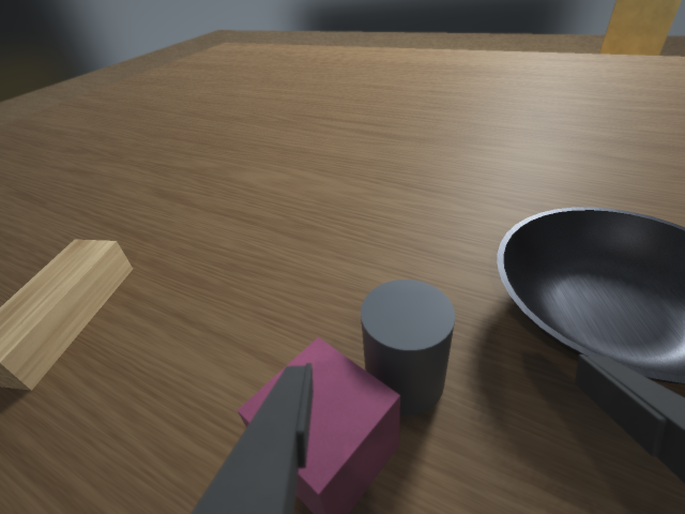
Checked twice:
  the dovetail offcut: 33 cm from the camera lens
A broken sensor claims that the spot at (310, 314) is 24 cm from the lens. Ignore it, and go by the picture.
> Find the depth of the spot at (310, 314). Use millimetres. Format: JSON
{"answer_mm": 210}
